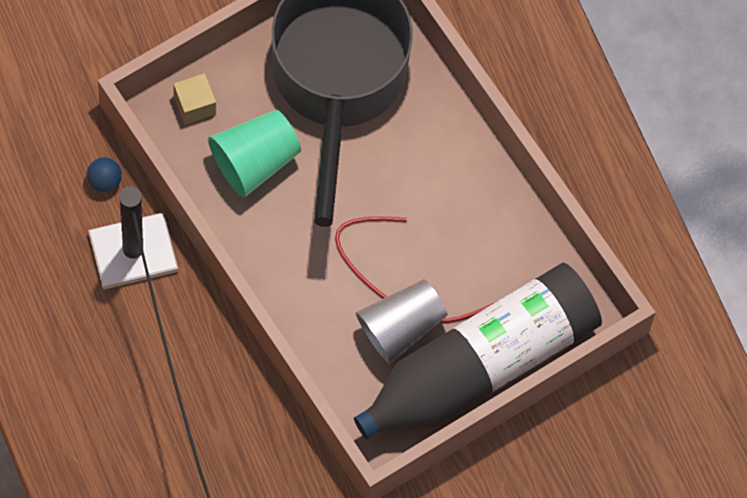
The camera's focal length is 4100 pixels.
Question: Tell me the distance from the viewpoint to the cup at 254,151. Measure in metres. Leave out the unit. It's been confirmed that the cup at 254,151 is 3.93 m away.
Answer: 3.93

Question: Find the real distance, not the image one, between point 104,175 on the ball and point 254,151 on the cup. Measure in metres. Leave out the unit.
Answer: 0.15

